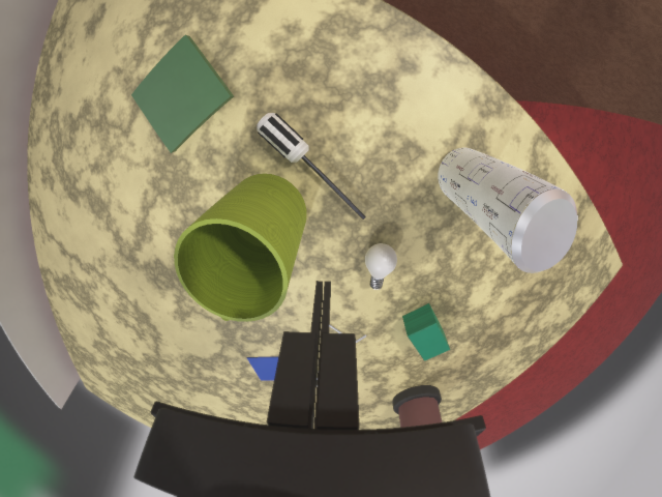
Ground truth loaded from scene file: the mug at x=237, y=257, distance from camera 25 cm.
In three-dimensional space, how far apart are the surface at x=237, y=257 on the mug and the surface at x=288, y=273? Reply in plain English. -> I get 10.2 cm.
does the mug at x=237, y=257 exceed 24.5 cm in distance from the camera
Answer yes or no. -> Yes
